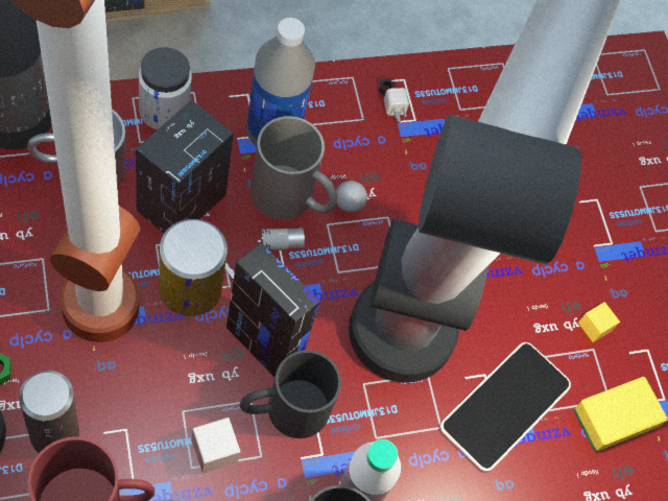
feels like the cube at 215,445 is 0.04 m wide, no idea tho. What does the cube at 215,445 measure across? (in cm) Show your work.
Distance from the camera ≈ 129.5 cm
Endpoints: (195, 451), (235, 439)
Span in the image = √((235 − 195)² + (451 − 439)²) = 42 px
Focal length ≈ 1200 px
True span = distance from the camera × span in the image ÷ focal length = 129.5 × 42 ÷ 1200 = 4.5 cm
